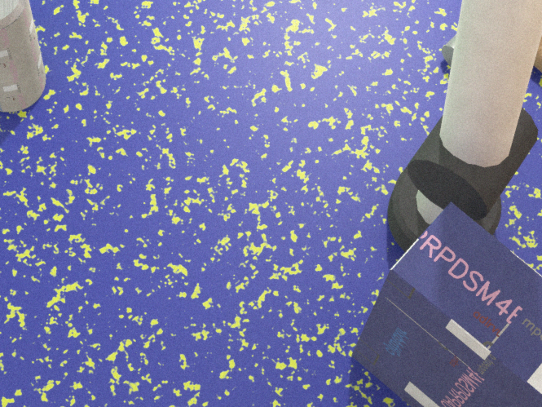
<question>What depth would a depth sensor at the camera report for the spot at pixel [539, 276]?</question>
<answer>Roughly 77.5cm.</answer>
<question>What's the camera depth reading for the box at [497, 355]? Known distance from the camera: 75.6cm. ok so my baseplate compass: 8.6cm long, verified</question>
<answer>75.6cm.</answer>
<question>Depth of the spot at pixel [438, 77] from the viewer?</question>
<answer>Roughly 104.1cm.</answer>
